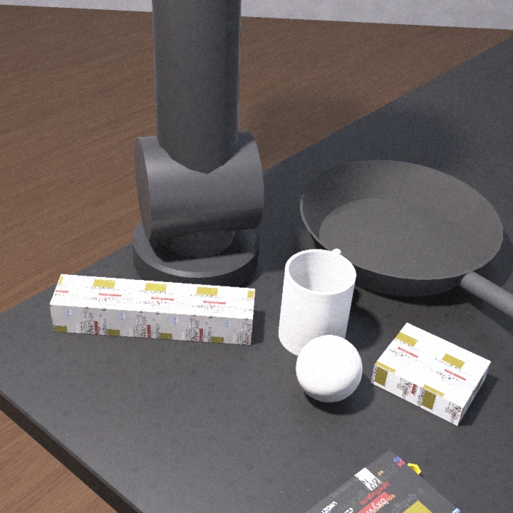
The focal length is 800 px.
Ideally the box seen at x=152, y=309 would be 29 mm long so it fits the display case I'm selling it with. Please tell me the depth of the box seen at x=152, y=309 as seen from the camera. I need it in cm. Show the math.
True size ≈ 19.4 cm
Edge pixels: (51, 302), (252, 317)
Size in the image = √((252 - 51)² + (317 - 302)²) = 202 px
Depth = focal length · true size / size in the image = 800 · 19.4 / 202 = 76.8 cm
